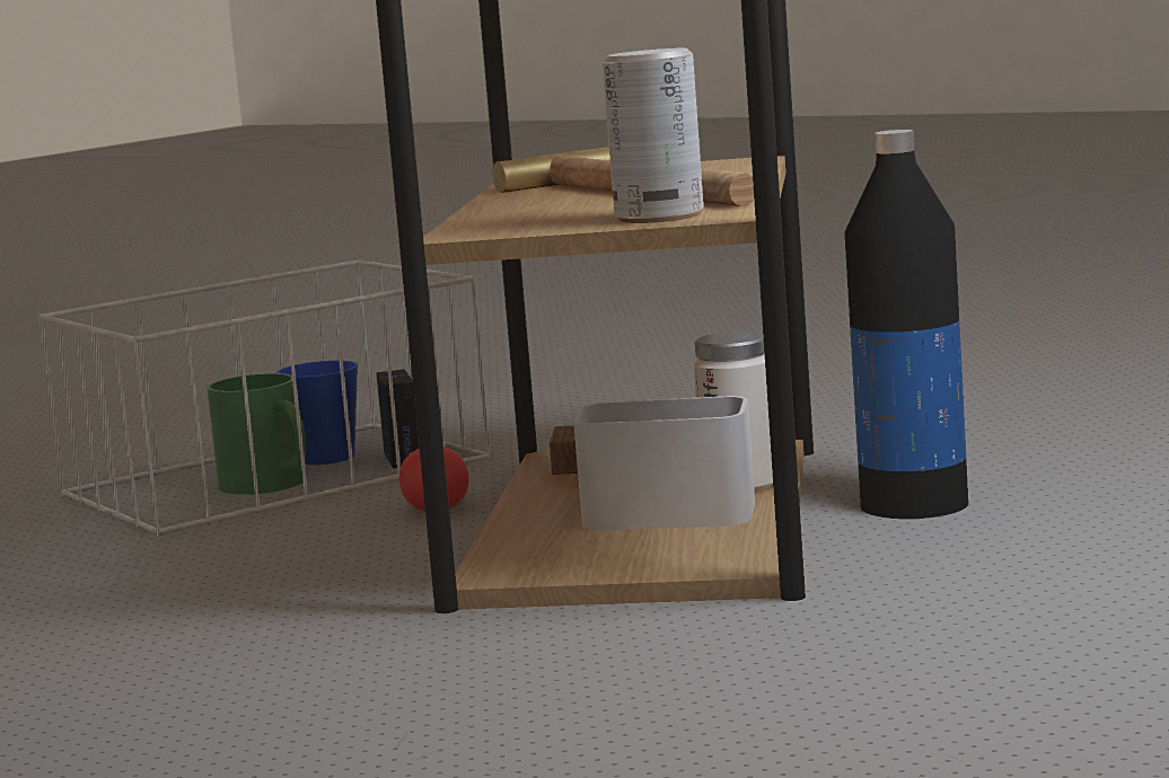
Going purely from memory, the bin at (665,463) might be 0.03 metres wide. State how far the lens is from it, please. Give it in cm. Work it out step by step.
Actual size: about 13.9 cm
Edge pixels: (578, 468), (751, 459)
Size in the image = sqrt((751 - 578)^2 + (468 - 459)^2) = 173 px
Focal length: about 2200 px
Depth = focal length * actual size / size in the image = 2200 * 13.9 / 173 = 176.8 cm
